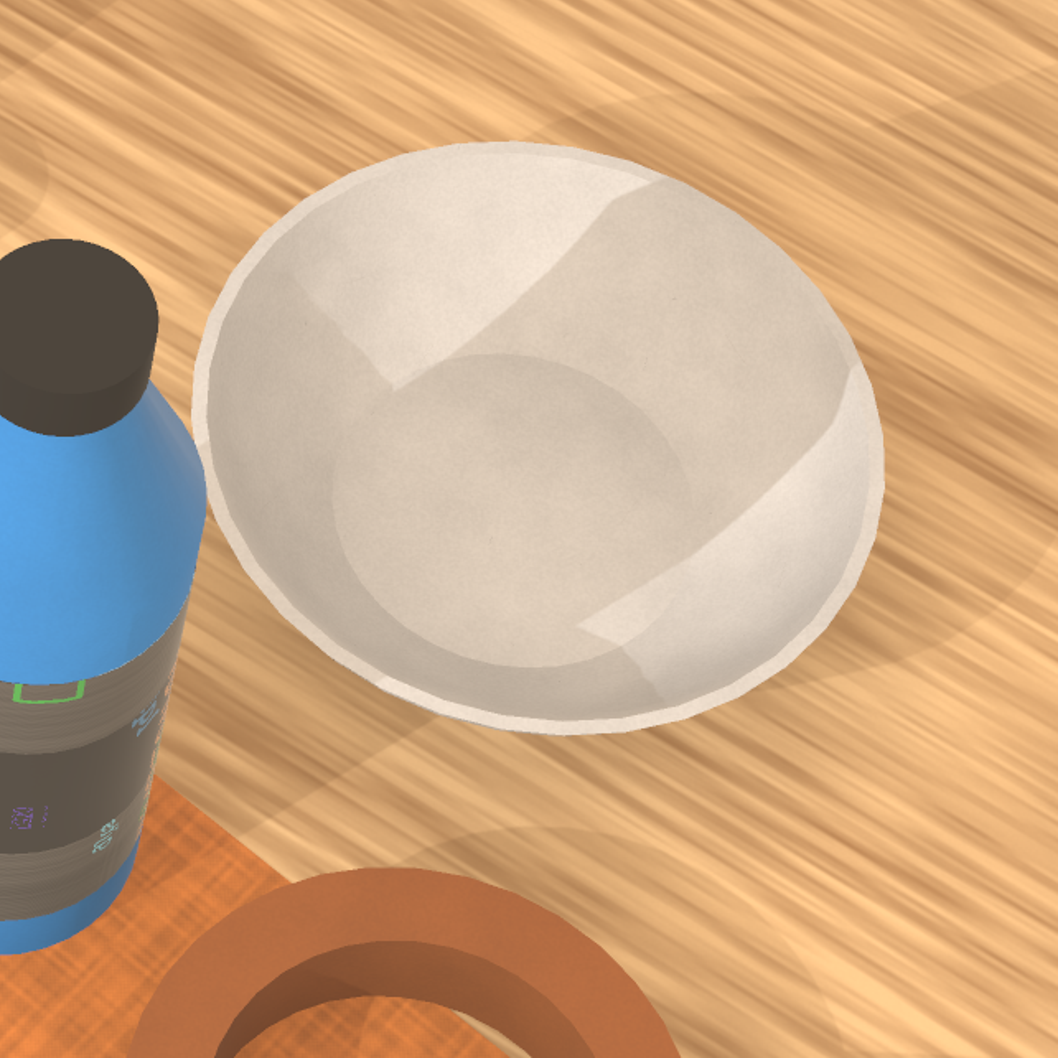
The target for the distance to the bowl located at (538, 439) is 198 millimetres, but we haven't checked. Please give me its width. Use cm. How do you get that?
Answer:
Distance ~ 94.9 cm
Opposite edges: (198, 351), (876, 526)
Size in the image = sqrt((876 - 198)**2 + (526 - 351)**2) = 700 px
Focal length ~ 4860 px
Real size = distance * size in the image / focal length = 94.9 * 700 / 4860 = 13.7 cm
